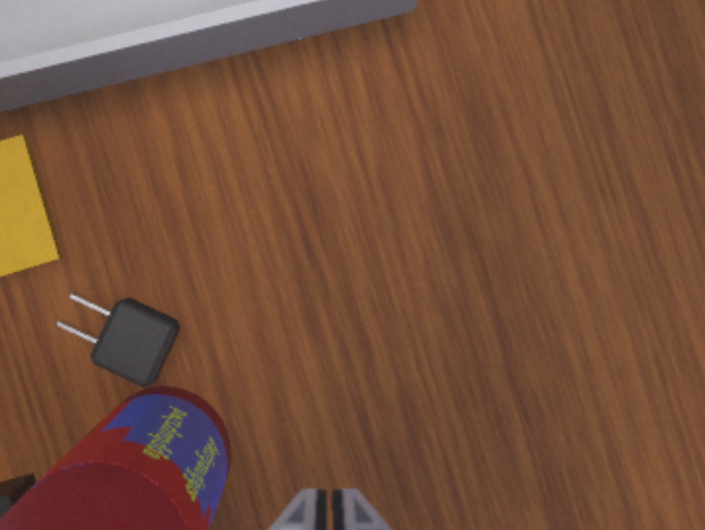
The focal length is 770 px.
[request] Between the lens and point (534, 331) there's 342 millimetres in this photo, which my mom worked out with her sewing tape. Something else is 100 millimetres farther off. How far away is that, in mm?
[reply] 442 millimetres
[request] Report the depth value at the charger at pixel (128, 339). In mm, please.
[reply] 320 millimetres
